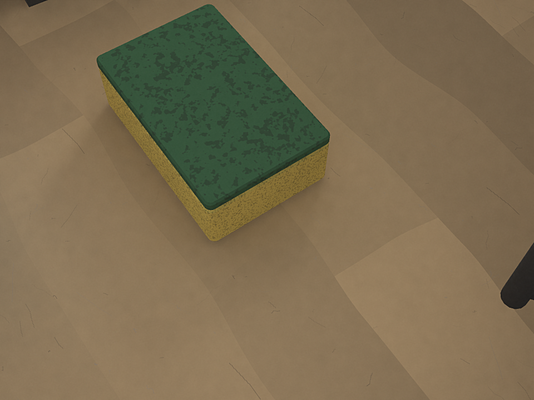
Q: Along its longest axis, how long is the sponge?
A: 116 mm.
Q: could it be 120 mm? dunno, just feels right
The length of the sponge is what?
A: 116 mm or so.
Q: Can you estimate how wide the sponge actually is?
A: roughly 79 mm
